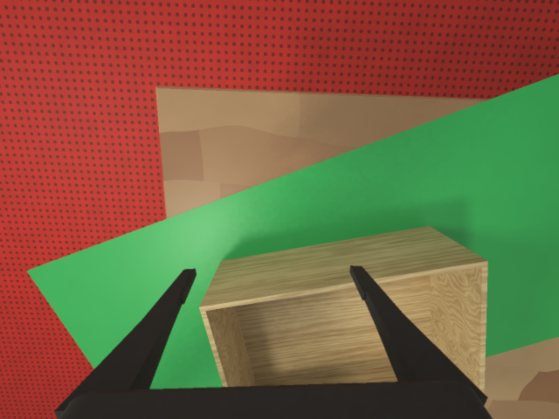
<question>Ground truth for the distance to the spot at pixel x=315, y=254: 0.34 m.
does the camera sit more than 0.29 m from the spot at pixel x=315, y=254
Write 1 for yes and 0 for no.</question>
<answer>1</answer>
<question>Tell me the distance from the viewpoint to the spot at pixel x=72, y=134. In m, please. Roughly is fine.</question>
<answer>1.16 m</answer>
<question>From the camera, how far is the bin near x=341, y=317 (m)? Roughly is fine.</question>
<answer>0.39 m</answer>
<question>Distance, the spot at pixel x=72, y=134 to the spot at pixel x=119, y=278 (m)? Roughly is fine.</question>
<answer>1.12 m</answer>
